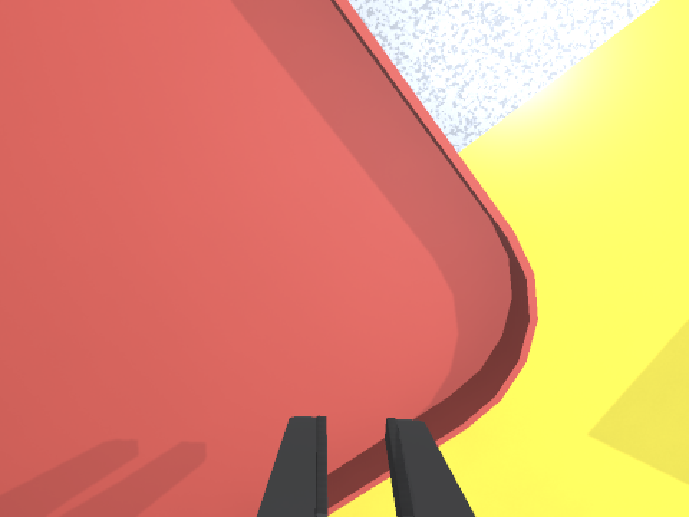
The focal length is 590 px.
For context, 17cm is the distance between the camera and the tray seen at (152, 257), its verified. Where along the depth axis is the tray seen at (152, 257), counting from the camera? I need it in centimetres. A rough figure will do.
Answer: 17cm.
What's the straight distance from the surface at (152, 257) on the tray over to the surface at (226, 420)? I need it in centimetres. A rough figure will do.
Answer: About 6cm.
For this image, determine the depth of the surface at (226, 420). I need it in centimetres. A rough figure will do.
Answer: About 19cm.
